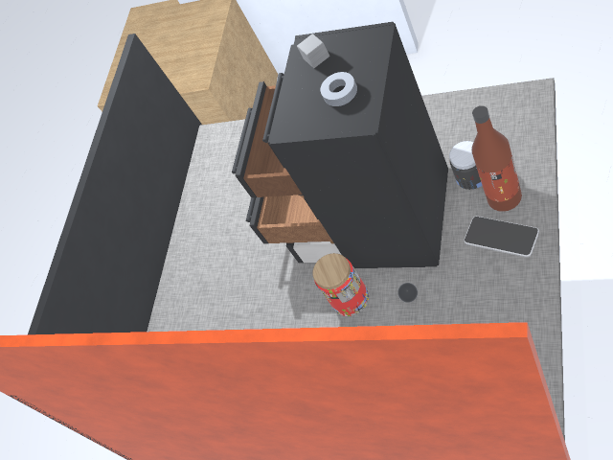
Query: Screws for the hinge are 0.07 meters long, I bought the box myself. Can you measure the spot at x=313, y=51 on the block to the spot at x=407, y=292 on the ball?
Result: 0.55 meters.
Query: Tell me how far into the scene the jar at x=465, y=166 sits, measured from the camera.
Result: 1.73 meters.
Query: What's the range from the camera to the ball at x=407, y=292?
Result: 1.68 meters.
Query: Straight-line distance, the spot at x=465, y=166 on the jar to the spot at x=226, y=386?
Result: 0.76 meters.
